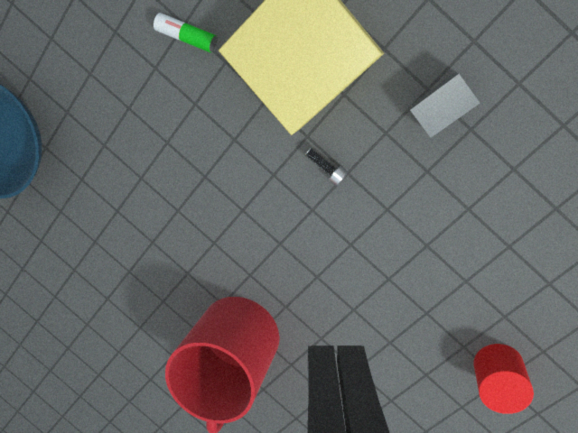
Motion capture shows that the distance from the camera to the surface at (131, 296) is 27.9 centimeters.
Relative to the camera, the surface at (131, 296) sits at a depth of 27.9 centimeters.
